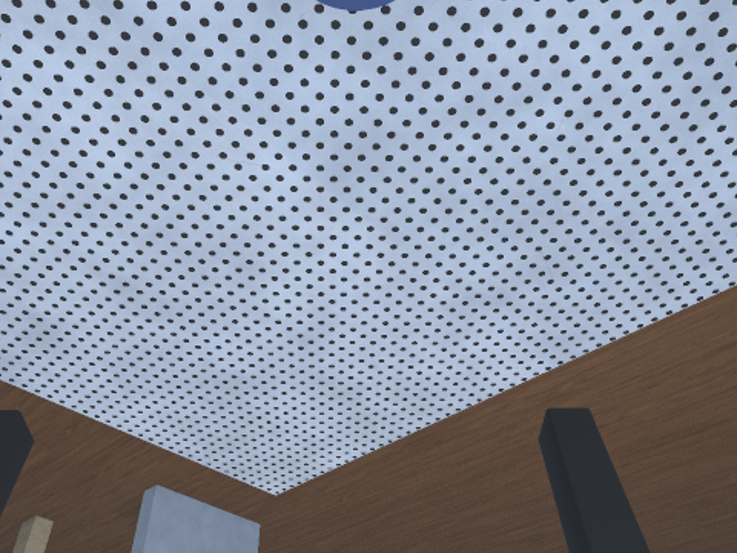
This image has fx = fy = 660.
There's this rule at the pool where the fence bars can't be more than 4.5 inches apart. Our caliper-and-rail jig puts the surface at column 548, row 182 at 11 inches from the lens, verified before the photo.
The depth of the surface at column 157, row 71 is 9.3 inches.
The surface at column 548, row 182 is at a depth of 11 inches.
